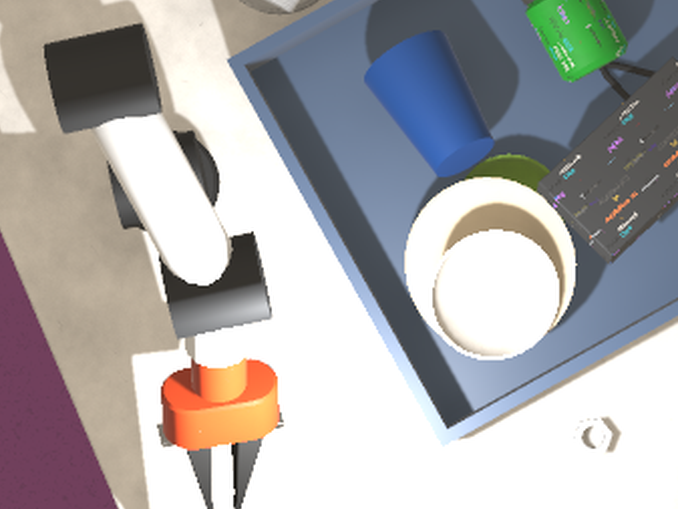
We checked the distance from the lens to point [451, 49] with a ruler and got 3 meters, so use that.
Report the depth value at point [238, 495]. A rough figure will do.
2.9 meters
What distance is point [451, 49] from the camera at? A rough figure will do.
3 meters
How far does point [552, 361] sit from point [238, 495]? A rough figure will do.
0.3 meters
